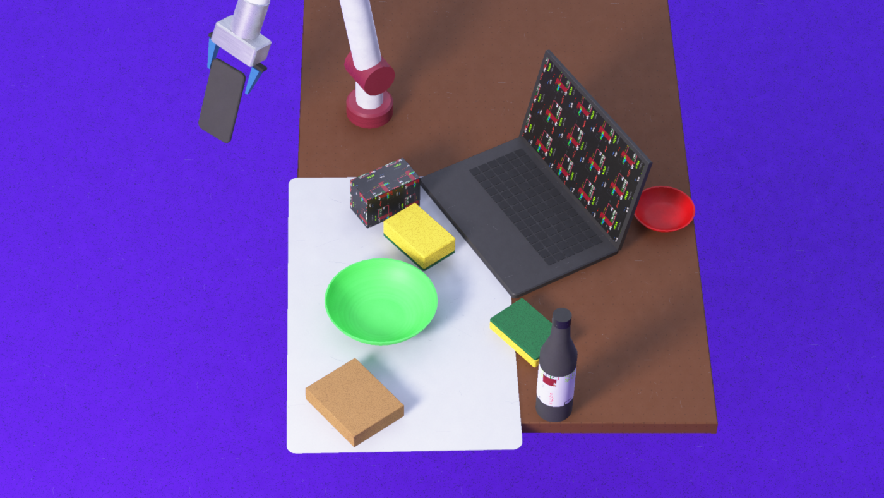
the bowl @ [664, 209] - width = 0.1 metres
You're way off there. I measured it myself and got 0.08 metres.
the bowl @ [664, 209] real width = 0.08 metres
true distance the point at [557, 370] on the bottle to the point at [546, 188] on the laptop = 0.42 metres
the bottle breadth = 0.05 metres
